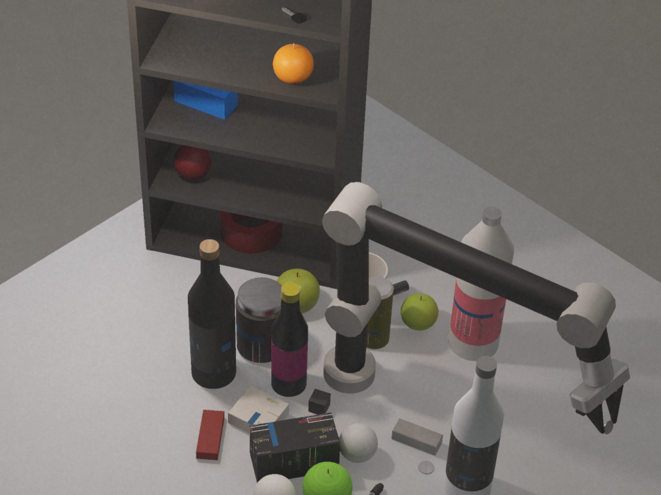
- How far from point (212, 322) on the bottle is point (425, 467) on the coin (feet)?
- Approx. 1.4 feet
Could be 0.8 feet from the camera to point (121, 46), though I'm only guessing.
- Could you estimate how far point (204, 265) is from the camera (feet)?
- Approx. 7.8 feet
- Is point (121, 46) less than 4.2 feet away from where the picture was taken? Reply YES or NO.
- NO
